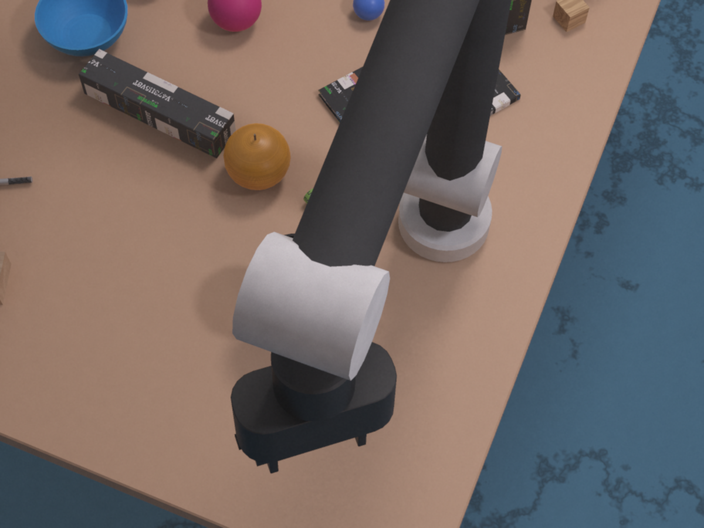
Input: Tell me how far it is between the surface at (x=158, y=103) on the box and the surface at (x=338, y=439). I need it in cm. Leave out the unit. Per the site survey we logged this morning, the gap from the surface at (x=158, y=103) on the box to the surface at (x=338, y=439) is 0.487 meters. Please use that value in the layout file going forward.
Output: 48.7
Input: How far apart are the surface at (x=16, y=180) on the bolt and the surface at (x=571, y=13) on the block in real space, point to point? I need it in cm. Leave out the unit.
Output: 55.8
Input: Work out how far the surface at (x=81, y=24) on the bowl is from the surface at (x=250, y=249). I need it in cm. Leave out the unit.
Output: 30.9
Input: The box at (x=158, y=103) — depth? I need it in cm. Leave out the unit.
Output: 118
